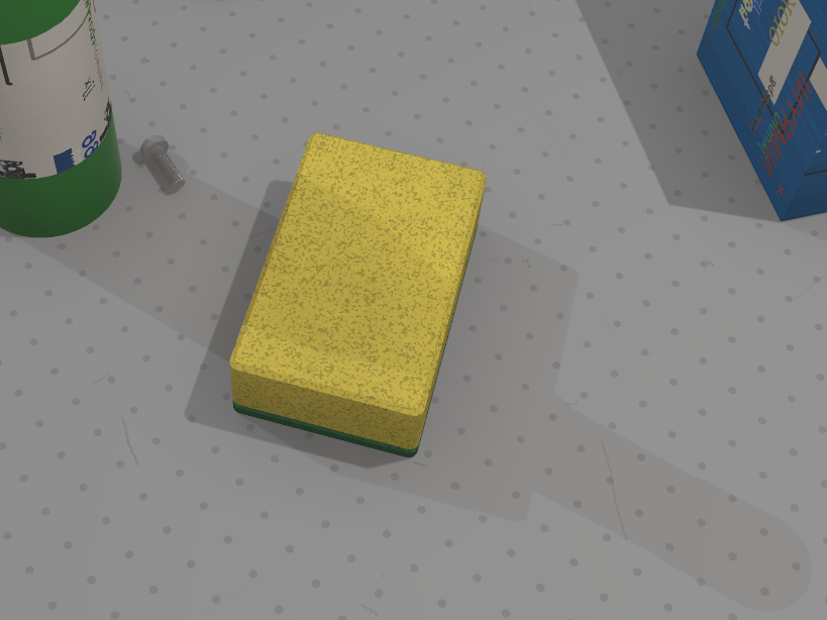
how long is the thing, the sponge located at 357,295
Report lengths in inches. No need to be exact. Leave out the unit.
4
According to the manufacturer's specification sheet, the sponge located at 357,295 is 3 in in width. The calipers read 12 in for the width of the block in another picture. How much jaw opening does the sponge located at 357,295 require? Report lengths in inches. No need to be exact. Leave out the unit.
3
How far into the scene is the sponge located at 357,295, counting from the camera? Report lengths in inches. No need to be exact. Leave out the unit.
22
